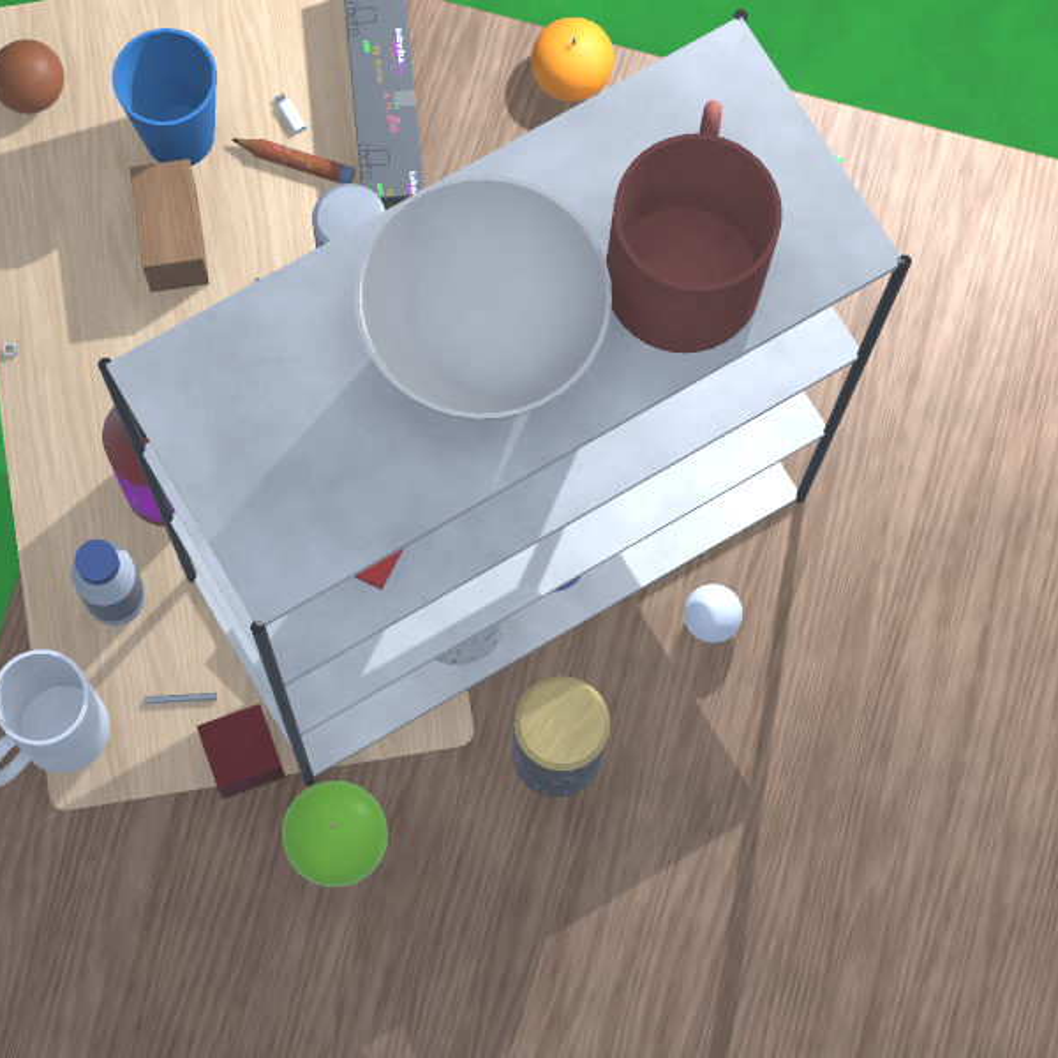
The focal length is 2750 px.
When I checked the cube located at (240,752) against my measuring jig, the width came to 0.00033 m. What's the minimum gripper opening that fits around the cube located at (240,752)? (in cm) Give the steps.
0.00033 m can't be right, so I'll go by the picture.
Depth ≈ 195.4 cm
Edges: (208, 762), (271, 740)
Span in the image = √((271 - 208)² + (762 - 740)²) = 67 px
Physical span = depth × span in the image / focal length = 195.4 × 67 / 2750 = 4.8 cm
